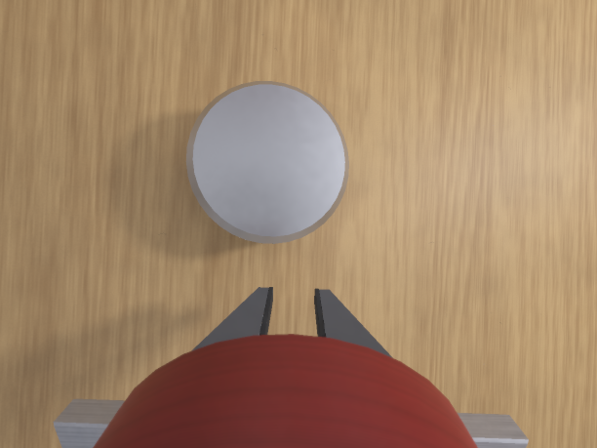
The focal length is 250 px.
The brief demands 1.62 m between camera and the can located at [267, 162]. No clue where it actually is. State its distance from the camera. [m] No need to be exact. 0.12 m
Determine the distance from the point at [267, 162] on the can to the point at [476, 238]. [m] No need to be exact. 0.17 m
